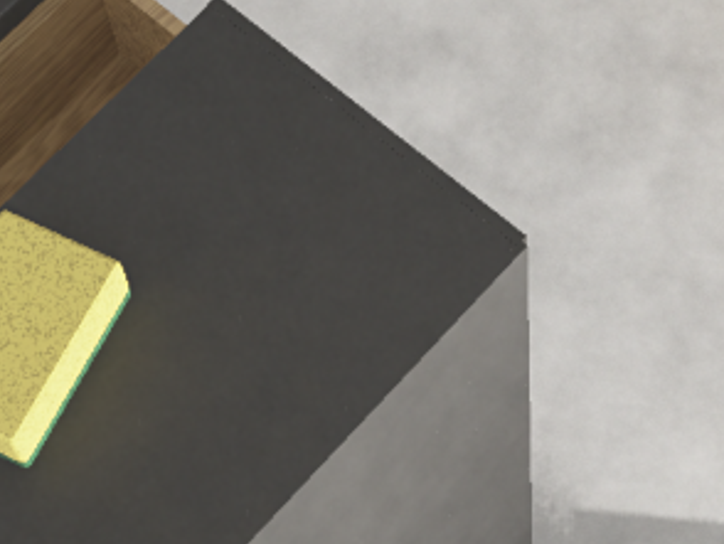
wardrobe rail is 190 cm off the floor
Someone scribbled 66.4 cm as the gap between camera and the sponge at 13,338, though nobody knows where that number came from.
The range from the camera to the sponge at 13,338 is 117.1 cm.
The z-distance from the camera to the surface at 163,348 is 120.1 cm.
